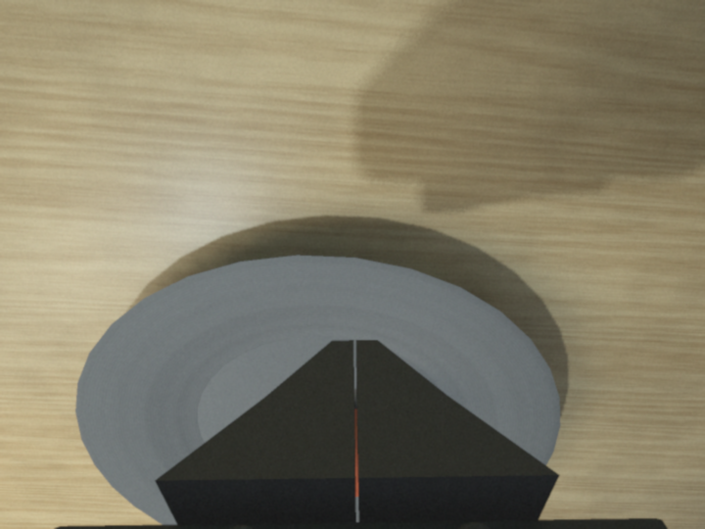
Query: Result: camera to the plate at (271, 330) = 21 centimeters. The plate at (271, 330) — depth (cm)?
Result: 21 centimeters
